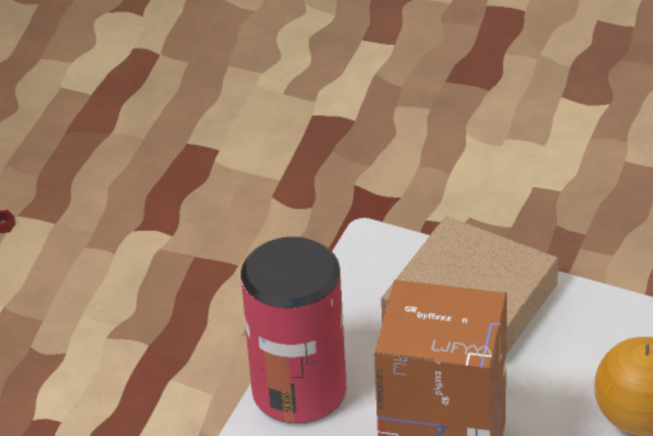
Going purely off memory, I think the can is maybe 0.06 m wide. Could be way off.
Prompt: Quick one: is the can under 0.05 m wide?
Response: no

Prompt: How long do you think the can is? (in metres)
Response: 0.13 m

